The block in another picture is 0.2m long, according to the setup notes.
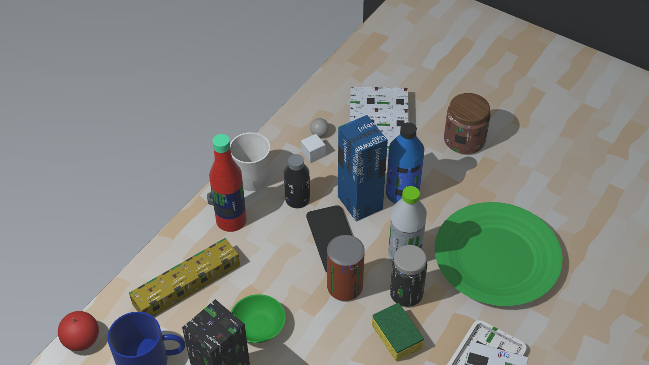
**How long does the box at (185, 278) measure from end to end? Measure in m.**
0.21

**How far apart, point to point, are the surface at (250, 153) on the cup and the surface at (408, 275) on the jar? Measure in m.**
0.45

